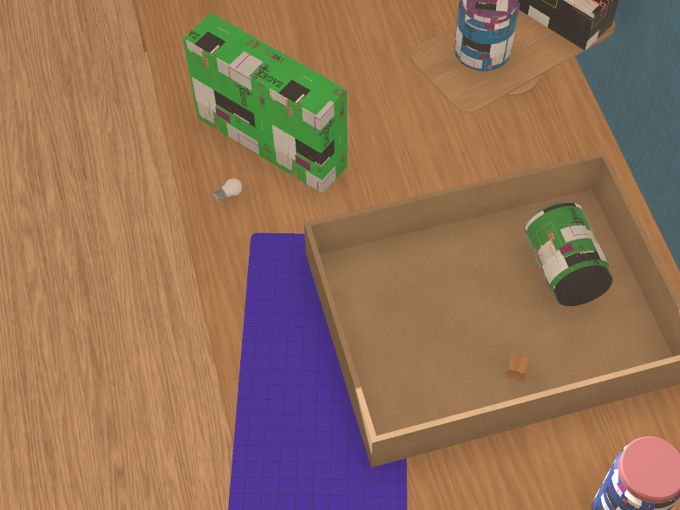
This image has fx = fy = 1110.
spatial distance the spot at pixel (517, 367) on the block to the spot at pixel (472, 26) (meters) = 0.45
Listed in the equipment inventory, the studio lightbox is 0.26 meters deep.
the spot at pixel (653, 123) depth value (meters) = 1.54
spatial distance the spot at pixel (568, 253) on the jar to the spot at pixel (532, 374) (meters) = 0.15
